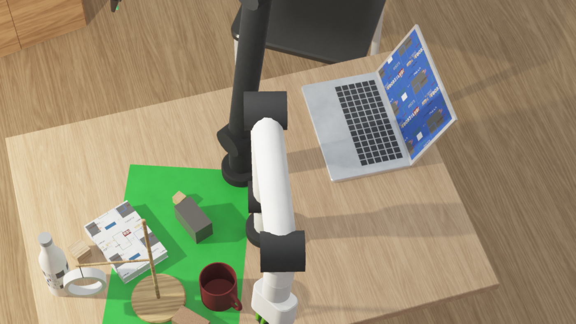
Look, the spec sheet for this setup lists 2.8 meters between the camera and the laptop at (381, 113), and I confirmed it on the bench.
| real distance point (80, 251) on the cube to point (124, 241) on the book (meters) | 0.11 |
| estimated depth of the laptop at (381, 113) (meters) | 2.8 |
